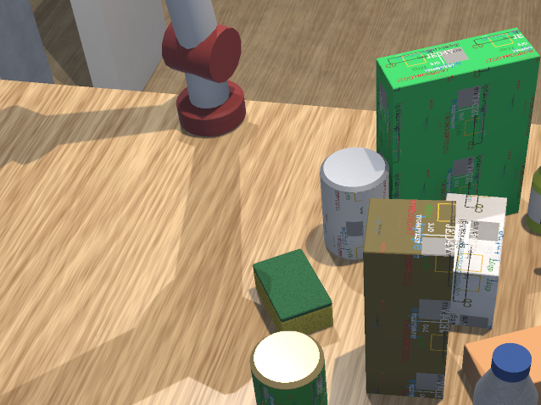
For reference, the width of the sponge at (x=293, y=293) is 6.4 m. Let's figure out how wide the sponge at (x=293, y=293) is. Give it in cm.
I think there's been a mix-up: it looks like 6.4 cm, not 6.4 m.
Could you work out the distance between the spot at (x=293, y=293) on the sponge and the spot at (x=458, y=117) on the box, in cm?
24.8 cm
